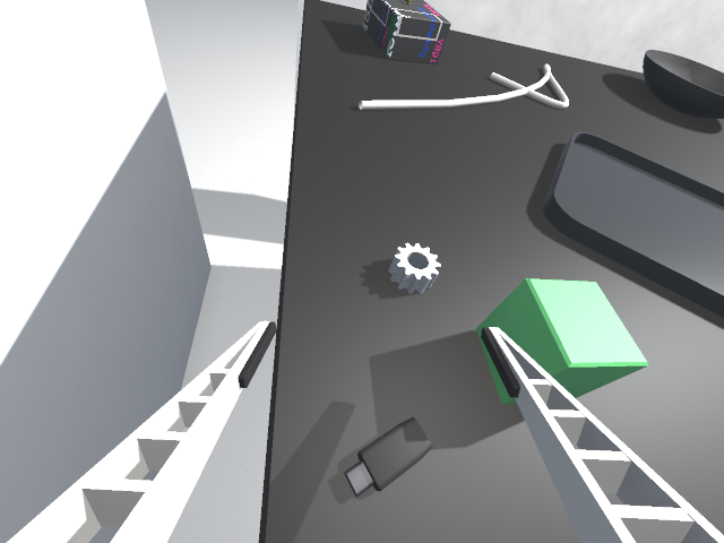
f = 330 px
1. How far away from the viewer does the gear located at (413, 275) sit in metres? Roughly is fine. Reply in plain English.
About 0.16 meters from the camera.
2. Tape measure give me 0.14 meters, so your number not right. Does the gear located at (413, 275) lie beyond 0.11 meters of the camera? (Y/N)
Y.
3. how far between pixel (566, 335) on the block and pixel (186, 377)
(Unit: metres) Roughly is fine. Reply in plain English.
It comes to 0.66 meters.
